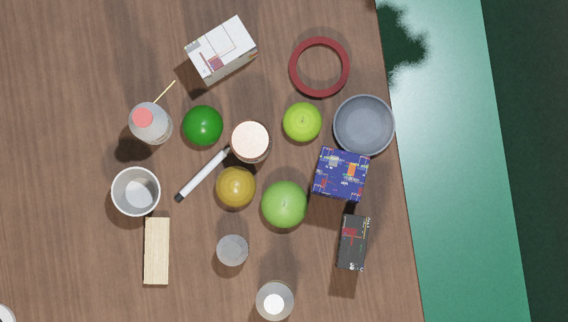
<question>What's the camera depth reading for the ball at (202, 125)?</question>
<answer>2.78 m</answer>
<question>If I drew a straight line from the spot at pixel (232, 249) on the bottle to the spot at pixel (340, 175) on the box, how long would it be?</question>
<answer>0.22 m</answer>
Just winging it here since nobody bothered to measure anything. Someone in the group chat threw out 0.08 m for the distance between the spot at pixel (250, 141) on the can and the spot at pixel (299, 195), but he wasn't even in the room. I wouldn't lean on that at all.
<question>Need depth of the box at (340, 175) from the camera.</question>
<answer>2.64 m</answer>
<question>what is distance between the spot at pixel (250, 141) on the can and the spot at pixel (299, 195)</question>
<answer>0.13 m</answer>
